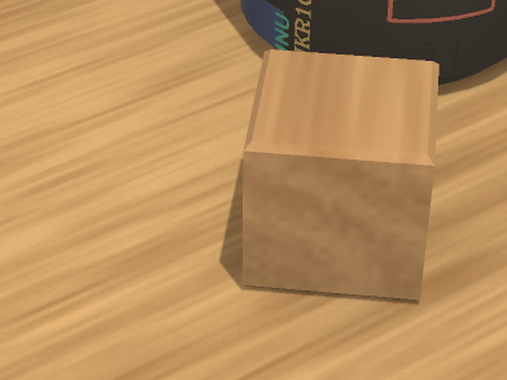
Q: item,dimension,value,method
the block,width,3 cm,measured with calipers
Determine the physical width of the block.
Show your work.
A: Physical span = 3.0 cm (from the question)
Answer: 3.0 cm
